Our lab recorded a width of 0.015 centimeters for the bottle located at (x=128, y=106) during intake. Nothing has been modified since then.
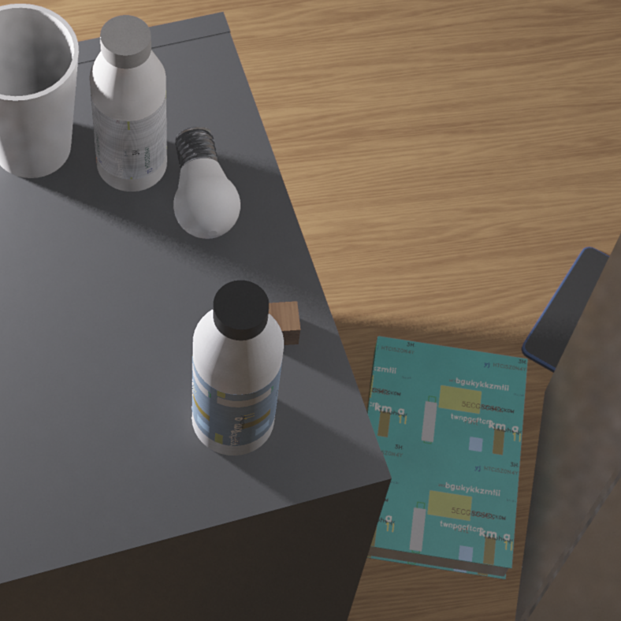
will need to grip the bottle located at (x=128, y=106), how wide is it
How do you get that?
0.015 centimeters can't be right, so I'll go by the picture.
Depth ≈ 96.8 cm
Opposite edges: (91, 105), (165, 101)
Span in pixels = √((165 − 91)² + (105 − 101)²) = 74 px
Focal length ≈ 1570 px
Physical span = depth × span in pixels ÷ focal length = 96.8 × 74 ÷ 1570 = 4.6 cm
